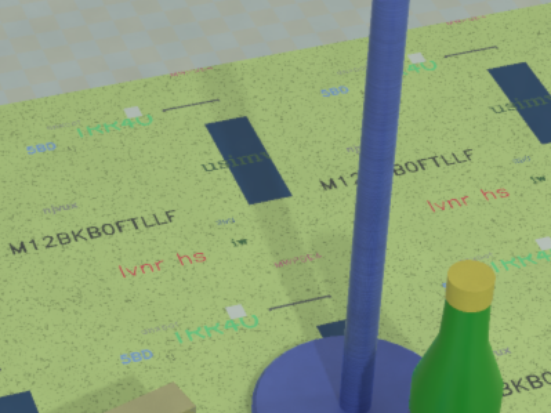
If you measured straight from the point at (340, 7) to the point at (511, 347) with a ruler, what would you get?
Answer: 203 cm.
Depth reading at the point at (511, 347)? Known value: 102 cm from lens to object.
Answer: 102 cm.
